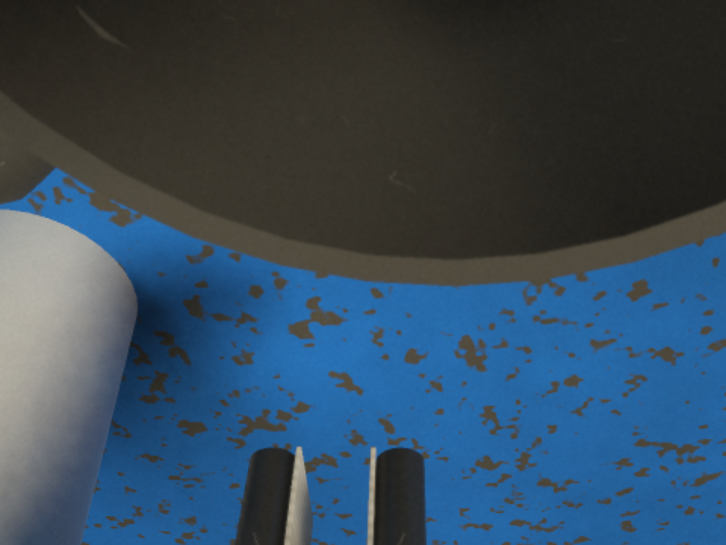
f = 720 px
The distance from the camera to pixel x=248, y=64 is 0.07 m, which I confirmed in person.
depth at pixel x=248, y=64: 0.07 m
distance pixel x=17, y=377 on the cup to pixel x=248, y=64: 0.096 m
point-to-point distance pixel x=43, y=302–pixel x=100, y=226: 0.026 m
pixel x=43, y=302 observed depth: 0.154 m
